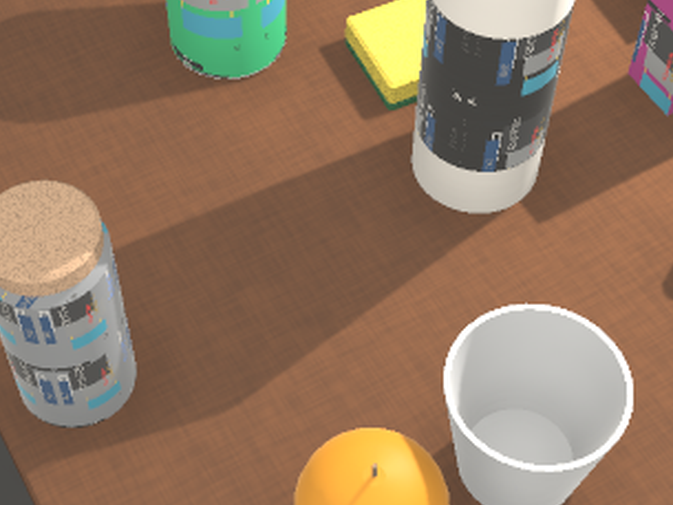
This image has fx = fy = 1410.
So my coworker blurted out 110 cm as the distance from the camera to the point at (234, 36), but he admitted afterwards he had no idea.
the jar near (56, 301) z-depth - 64.4 cm.
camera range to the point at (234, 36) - 84.8 cm.
